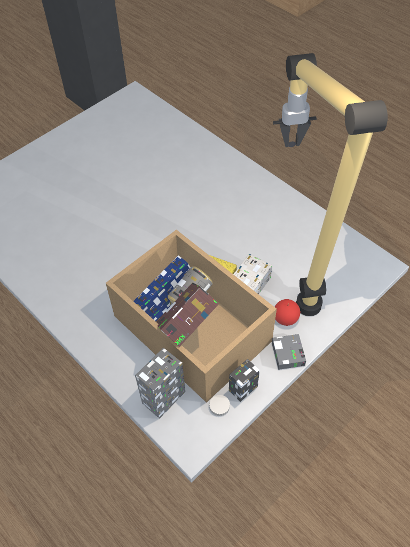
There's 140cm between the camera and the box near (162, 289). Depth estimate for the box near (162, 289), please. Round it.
140cm.

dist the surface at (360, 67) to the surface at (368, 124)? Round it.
258cm.

